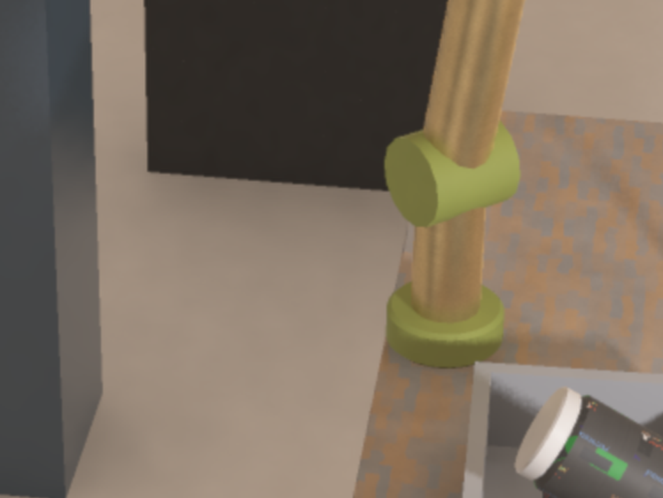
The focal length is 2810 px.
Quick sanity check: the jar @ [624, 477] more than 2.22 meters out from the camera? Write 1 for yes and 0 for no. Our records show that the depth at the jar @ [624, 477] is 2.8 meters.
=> 1
